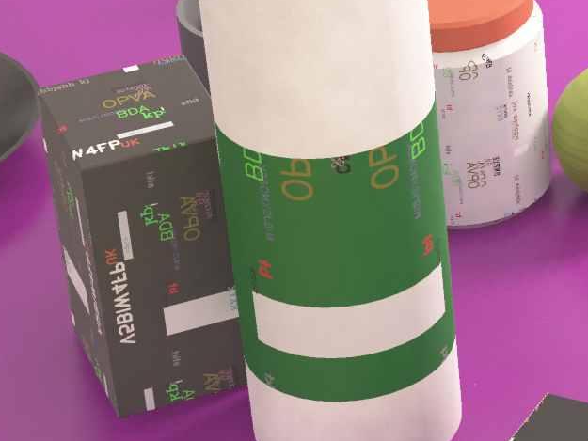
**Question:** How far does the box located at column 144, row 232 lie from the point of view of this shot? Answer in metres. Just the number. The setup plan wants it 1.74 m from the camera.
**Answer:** 1.35

